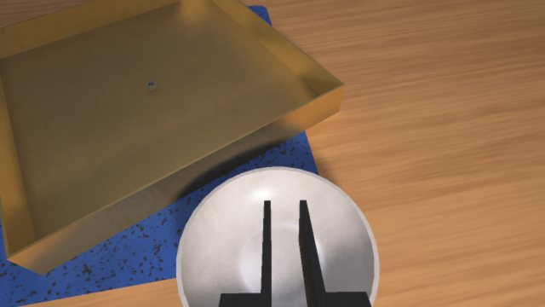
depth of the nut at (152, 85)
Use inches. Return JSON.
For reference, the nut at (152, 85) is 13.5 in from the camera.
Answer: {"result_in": 13.5}
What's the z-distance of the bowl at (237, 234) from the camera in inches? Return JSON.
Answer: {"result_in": 9.4}
